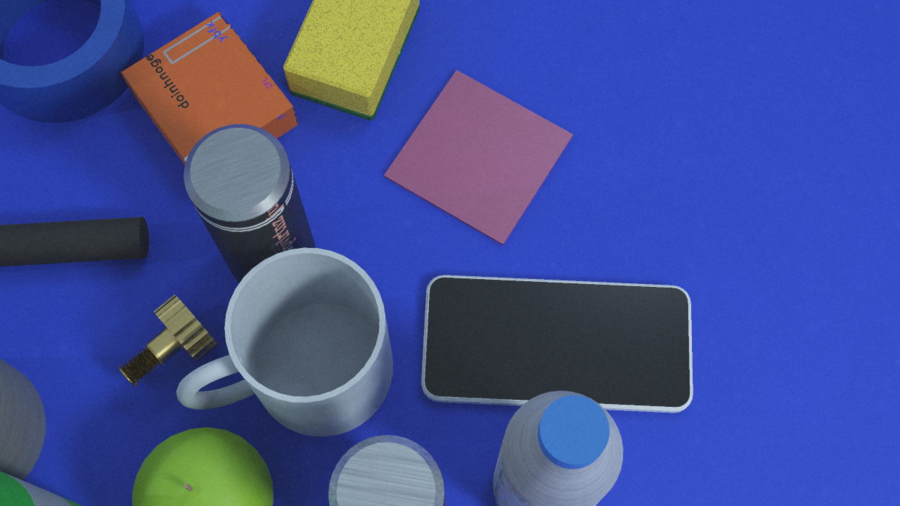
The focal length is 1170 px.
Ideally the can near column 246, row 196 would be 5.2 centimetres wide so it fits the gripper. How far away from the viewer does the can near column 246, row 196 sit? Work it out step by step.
Actual size ≈ 5.0 cm
Opposite edges: (201, 218), (293, 175)
Size in pixels = sqrt((293 - 201)^2 + (218 - 175)^2) = 102 px
Distance = focal length * actual size / size in pixels = 1170 * 5.0 / 102 = 57.4 cm
